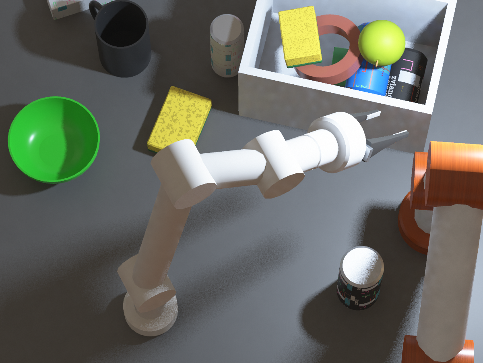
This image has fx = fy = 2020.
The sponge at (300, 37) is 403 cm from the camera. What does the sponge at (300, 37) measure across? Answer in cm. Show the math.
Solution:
Distance ≈ 403.0 cm (your figure)
Opposite edges: (282, 39), (318, 34)
Size in pixels = √((318 − 282)² + (39 − 34)²) = 36 px
Physical size = distance × size in pixels ÷ focal length = 403.0 × 36 ÷ 2020 = 7.2 cm
